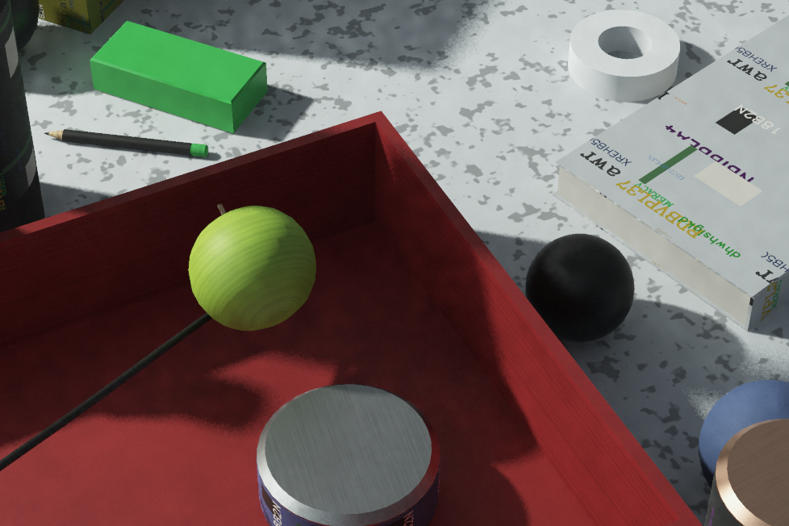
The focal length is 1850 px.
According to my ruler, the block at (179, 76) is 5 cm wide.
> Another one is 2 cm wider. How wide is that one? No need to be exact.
Going by the figure you gave, it's 7 cm.
